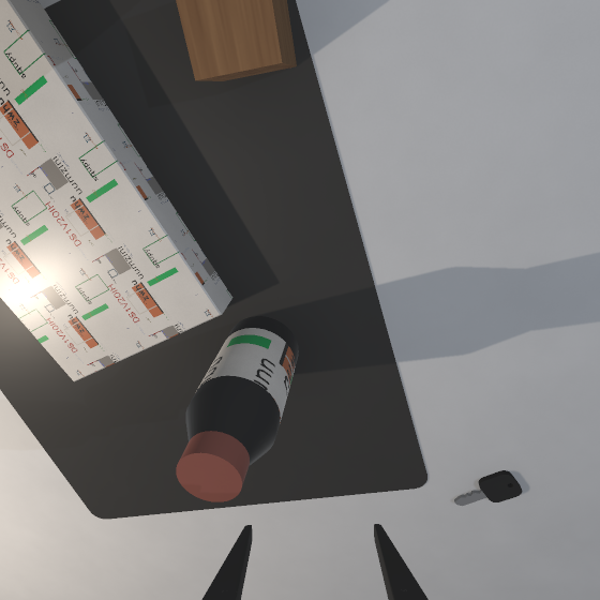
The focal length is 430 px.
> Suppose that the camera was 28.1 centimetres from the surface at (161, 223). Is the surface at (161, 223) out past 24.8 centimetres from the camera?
Yes.
